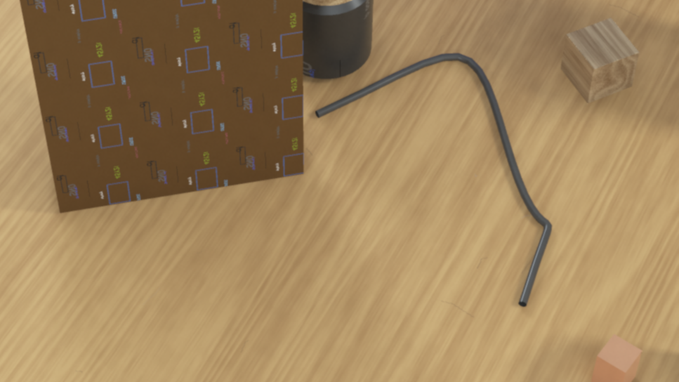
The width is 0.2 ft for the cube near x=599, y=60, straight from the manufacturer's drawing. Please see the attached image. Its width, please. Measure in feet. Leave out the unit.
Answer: 0.2
